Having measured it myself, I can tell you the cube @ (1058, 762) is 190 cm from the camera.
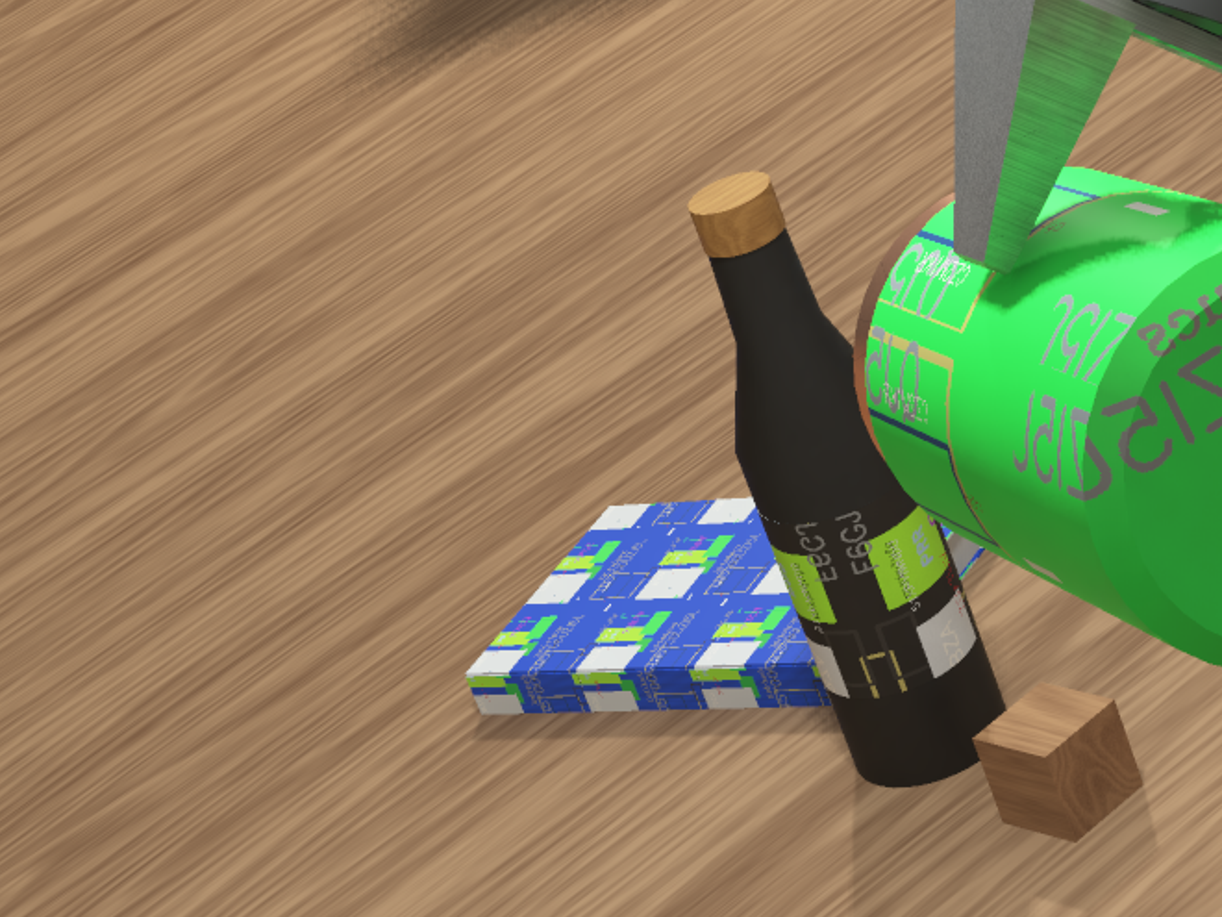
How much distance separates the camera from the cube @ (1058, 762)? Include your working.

Distance = 190.0 cm (your figure)
There's nothing to calculate: the depth is 190.0 cm.
